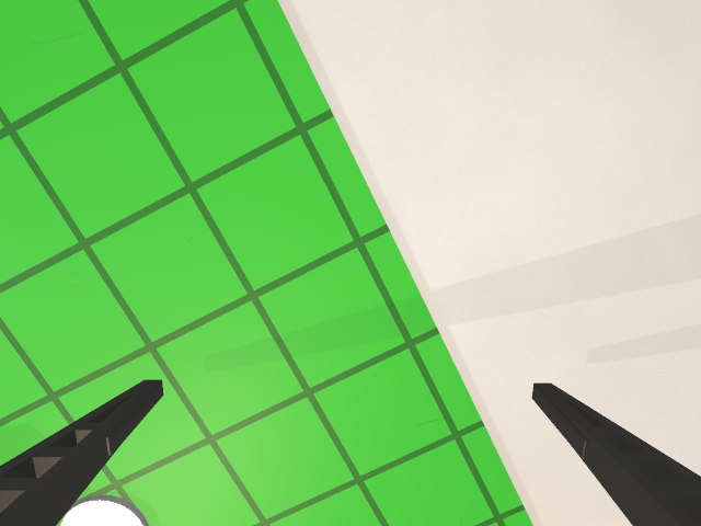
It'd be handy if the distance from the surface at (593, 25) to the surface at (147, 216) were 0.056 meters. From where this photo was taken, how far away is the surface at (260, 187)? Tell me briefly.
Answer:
I'd estimate 0.093 meters.
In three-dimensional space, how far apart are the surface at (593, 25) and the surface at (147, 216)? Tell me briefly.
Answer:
About 0.114 meters.
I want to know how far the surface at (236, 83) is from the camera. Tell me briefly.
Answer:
Approximately 0.089 meters.
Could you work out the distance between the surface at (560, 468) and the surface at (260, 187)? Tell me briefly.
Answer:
0.113 meters
